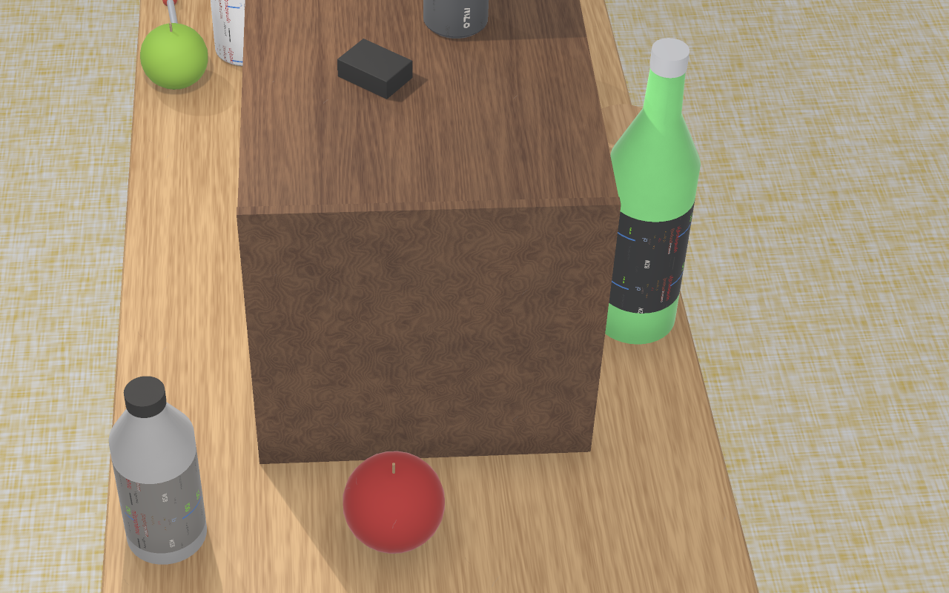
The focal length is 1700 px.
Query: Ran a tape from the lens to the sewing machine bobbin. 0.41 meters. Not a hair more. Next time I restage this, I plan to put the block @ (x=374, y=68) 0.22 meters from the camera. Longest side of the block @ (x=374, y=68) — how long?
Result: Approx. 0.05 meters.
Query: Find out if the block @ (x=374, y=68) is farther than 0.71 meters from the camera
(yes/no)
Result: Yes.
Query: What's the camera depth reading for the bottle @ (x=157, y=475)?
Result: Approx. 1.27 meters.
